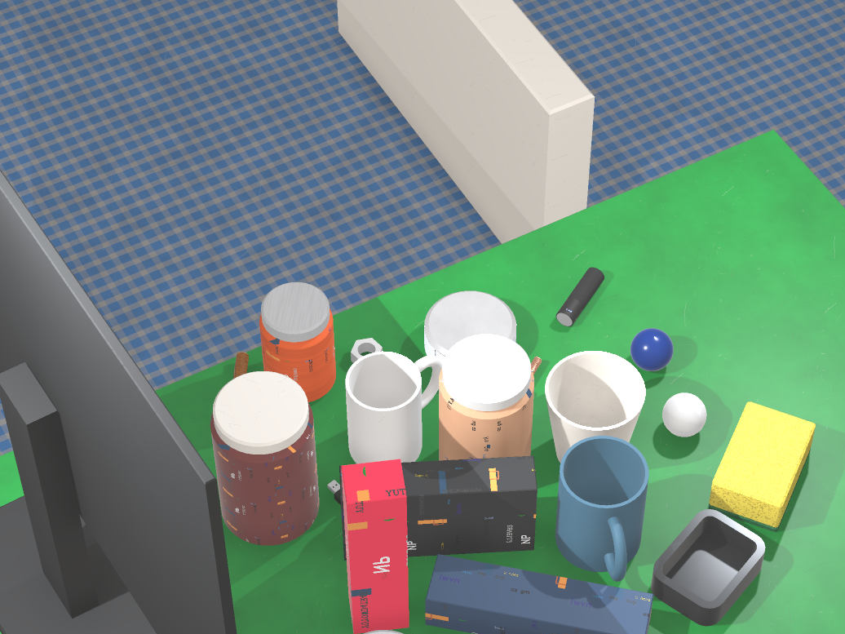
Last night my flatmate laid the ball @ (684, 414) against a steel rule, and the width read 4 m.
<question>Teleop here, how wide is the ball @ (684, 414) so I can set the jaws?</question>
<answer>About 4cm, going by the photo. Is 4 m a typo?</answer>
